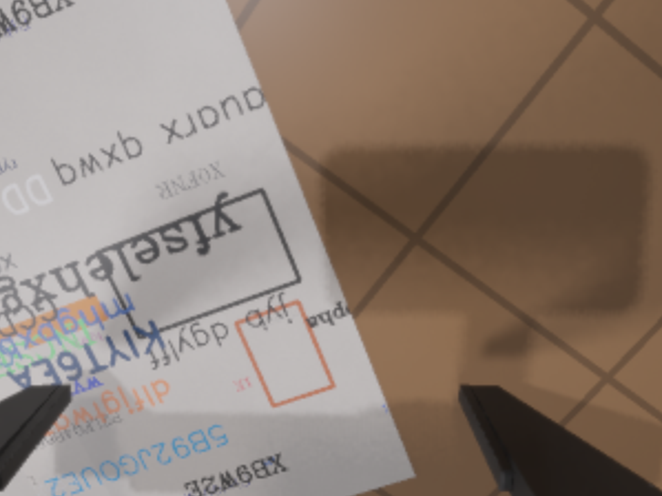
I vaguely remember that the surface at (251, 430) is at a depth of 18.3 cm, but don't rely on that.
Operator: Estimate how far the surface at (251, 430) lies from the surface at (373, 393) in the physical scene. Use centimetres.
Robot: 3.1cm
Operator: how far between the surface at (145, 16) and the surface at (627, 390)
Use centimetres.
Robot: 13.6cm
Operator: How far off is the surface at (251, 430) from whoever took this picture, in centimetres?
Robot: 14.3cm
